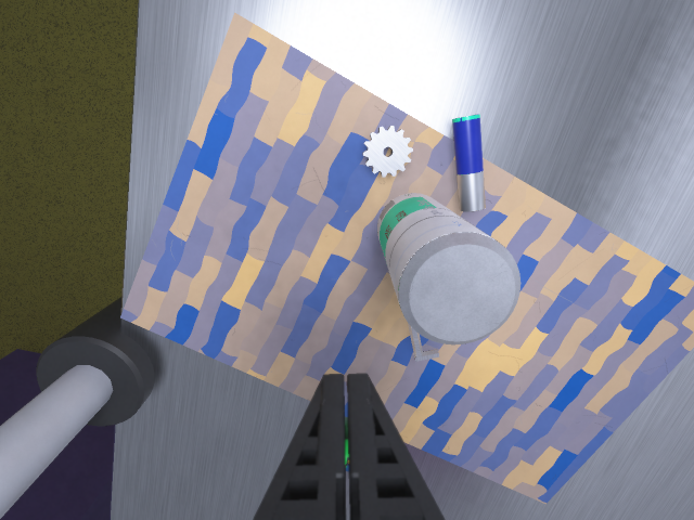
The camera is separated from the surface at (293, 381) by 32.6 centimetres.
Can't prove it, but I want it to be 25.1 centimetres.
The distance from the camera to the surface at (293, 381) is 32.6 centimetres.
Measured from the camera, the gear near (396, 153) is 25.5 centimetres away.
